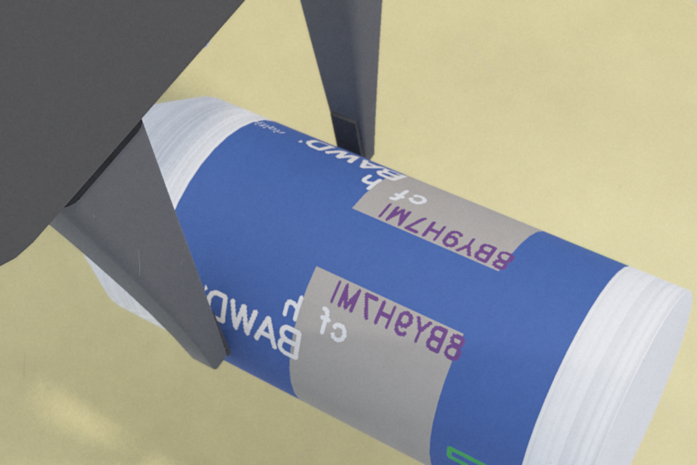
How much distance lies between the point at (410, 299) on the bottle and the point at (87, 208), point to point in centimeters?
Looks like 8.5 cm.
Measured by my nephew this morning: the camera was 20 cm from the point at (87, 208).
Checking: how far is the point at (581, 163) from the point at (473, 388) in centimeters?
Straight line: 19.3 cm.
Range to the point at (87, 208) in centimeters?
The stated value is 20 cm.
